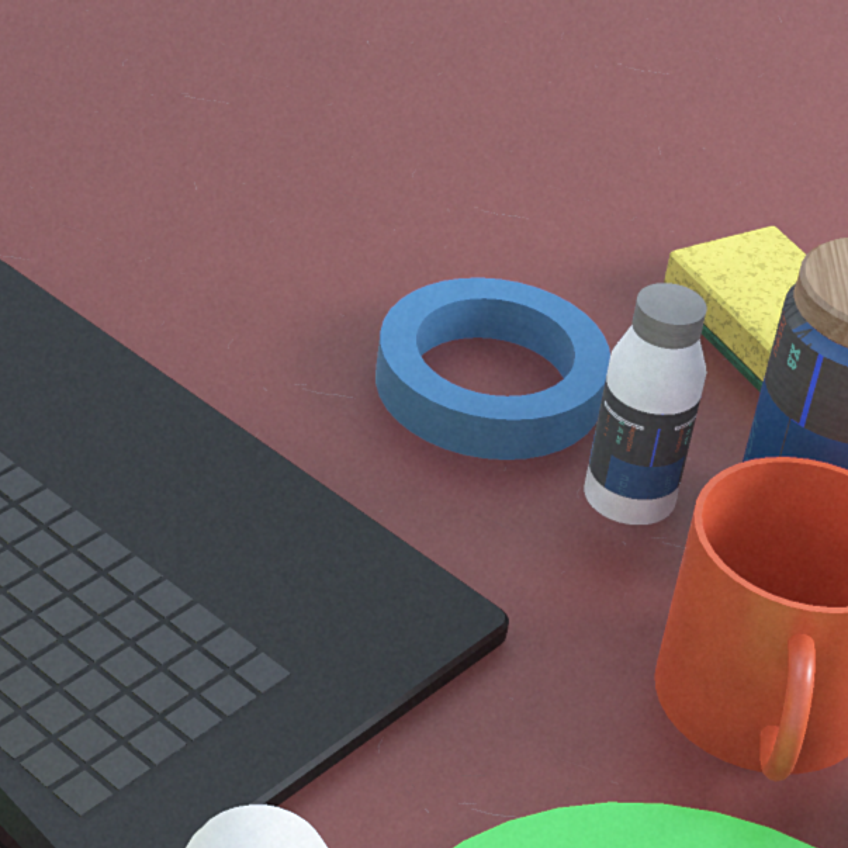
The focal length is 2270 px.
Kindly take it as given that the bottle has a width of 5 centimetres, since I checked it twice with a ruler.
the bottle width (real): 5 centimetres.
